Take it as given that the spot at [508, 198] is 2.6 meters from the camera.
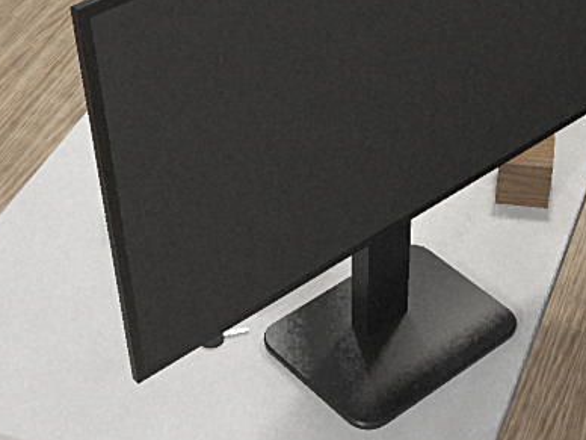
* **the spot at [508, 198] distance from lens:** 2.6 meters
